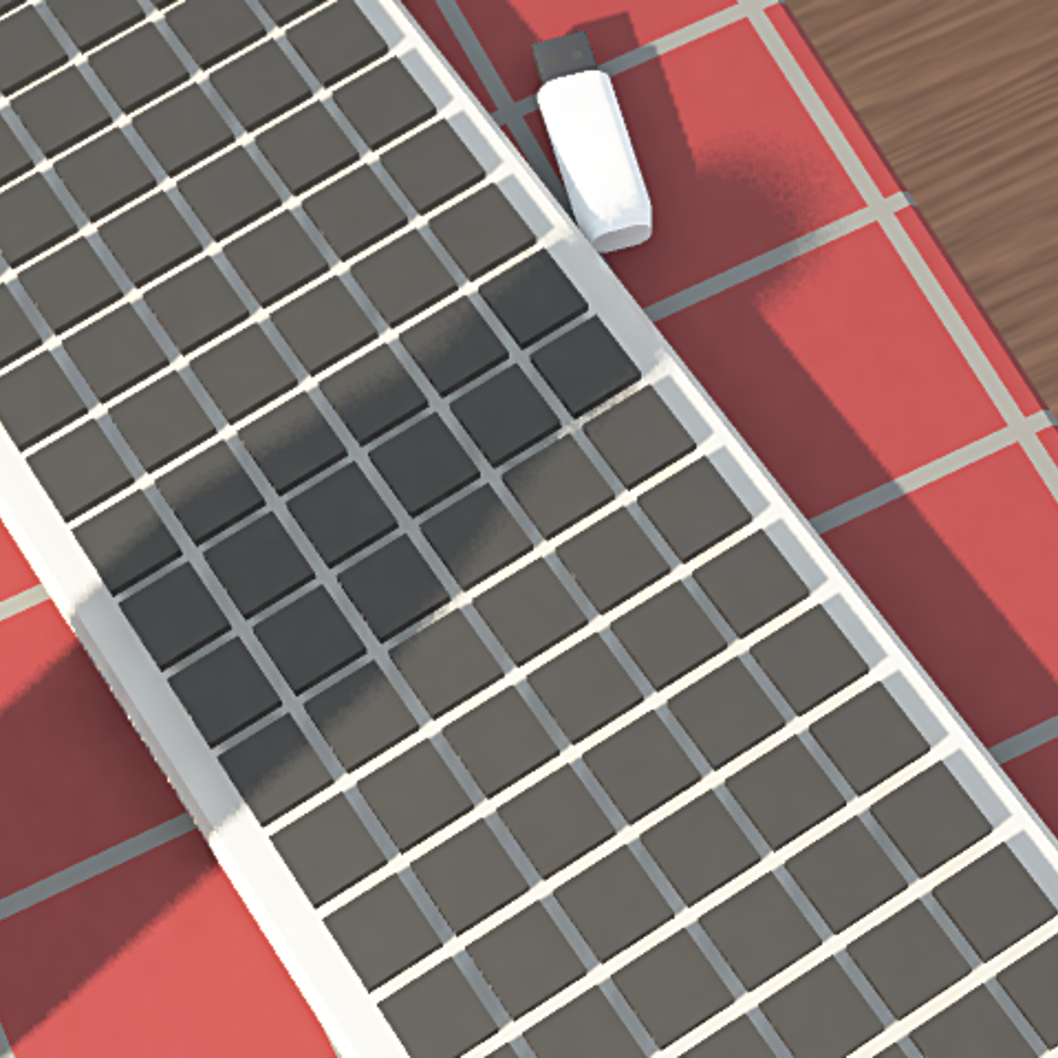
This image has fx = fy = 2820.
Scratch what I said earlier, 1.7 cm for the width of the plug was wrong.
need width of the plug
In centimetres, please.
around 1.5 cm

